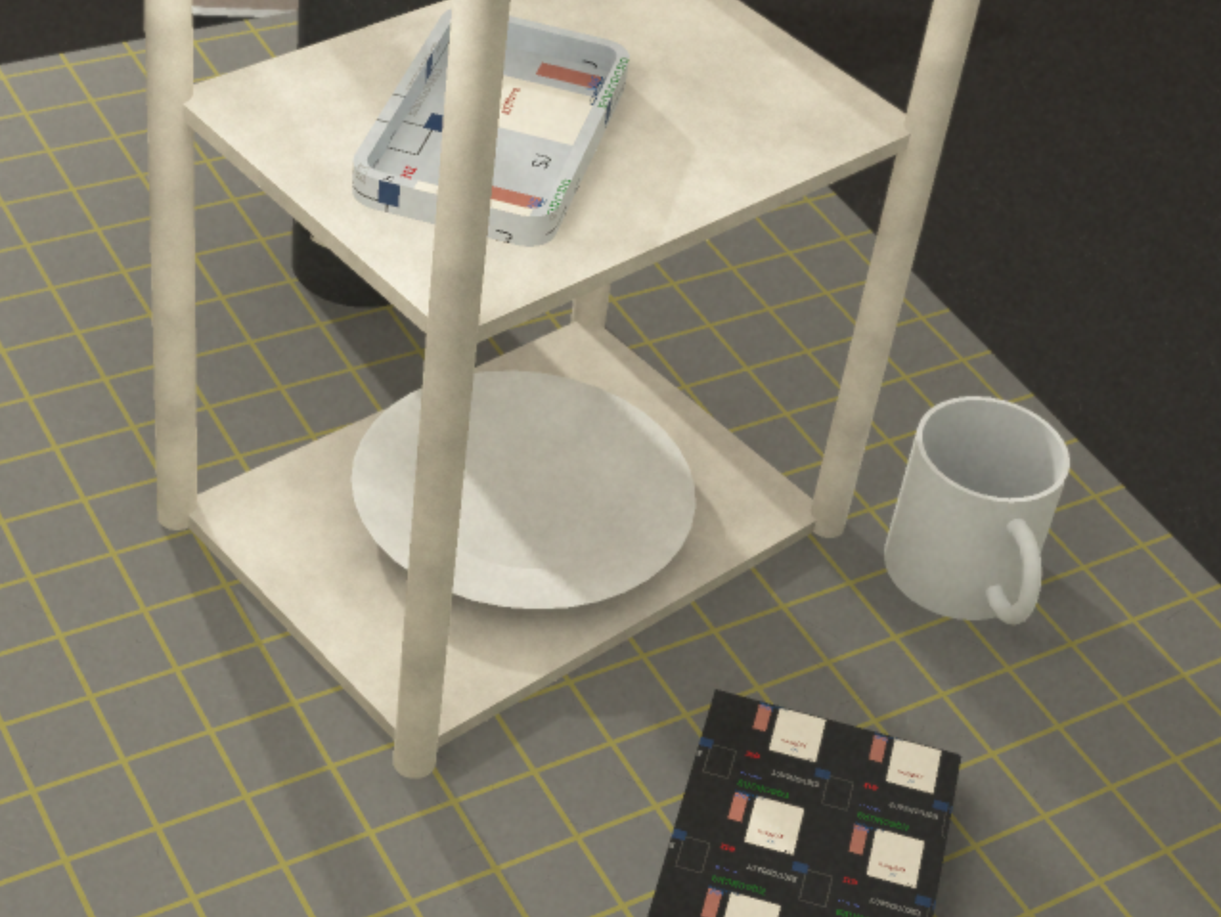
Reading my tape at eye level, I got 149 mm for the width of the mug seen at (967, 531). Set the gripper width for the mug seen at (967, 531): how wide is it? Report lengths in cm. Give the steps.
True span ≈ 14.9 cm (as stated)
Answer: 14.9 cm
